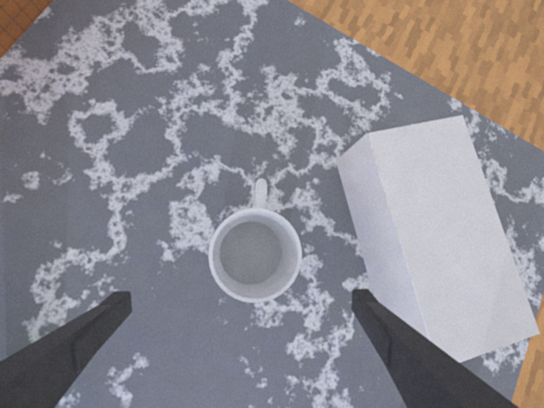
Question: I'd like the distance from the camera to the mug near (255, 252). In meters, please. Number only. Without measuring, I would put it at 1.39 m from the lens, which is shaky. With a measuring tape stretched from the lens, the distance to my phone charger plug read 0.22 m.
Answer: 0.32

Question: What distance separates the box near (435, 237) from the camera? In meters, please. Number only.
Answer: 0.26

